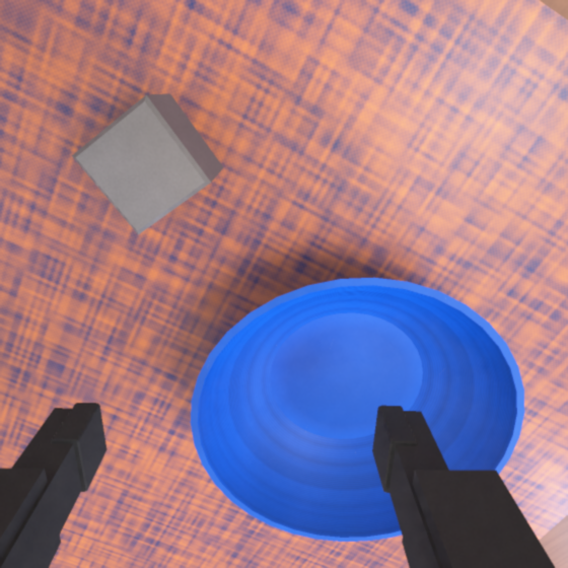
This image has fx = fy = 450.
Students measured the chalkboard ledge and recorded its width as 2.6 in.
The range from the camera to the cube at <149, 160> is 5.9 in.
